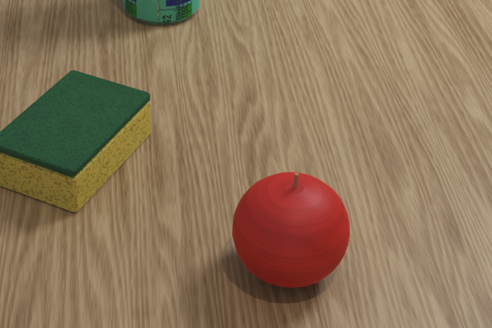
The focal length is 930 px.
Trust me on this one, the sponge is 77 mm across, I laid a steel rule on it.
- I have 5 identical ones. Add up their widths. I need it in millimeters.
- 385 mm
